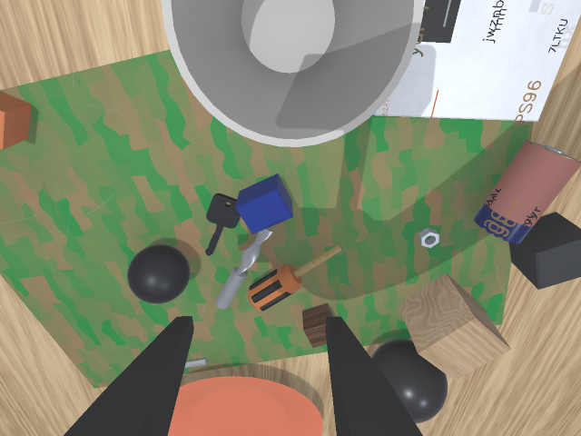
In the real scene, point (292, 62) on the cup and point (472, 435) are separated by 0.47 m, point to point.
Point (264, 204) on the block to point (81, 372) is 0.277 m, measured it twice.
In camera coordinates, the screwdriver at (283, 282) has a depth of 0.253 m.
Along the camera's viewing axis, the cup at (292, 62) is 0.193 m out.
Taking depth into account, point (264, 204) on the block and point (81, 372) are 0.277 m apart.
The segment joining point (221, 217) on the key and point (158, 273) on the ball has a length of 0.057 m.
